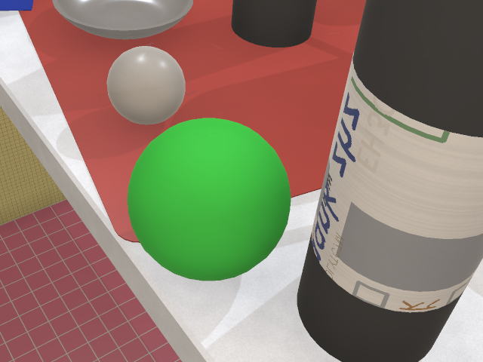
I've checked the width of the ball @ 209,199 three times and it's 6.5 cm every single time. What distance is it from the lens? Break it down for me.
Physical size = 6.5 cm (from the question)
Edge pixels: (127, 199), (290, 199)
Size in the image = 290 − 127 = 163 px
Focal length ≈ 560 px
Depth = focal length × physical size ÷ size in the image = 560 × 6.5 ÷ 163 = 22.3 cm
